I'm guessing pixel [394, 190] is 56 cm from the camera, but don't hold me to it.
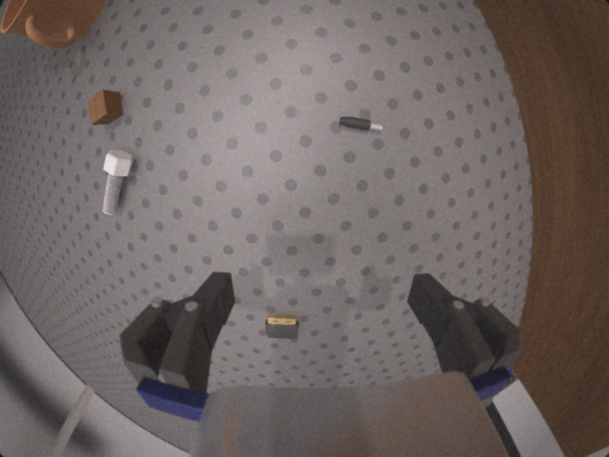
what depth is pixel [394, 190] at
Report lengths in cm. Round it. 19 cm
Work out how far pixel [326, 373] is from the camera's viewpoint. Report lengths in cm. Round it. 27 cm
